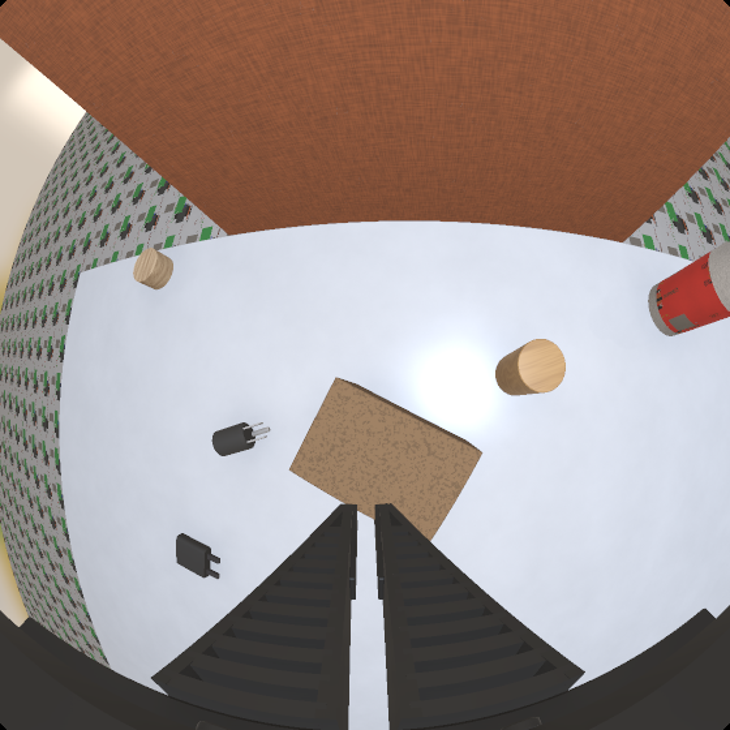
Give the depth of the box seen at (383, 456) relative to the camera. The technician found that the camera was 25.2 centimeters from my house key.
~19.5 centimeters
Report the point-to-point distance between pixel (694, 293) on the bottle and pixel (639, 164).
~47.6 centimeters
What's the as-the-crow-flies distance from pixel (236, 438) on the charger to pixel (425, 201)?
~66.6 centimeters
